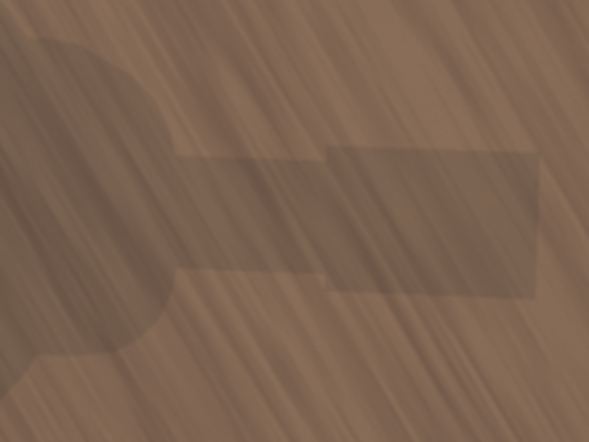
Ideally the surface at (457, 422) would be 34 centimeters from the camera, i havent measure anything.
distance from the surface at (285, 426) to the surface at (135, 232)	4 centimeters.
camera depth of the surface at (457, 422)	19 centimeters.
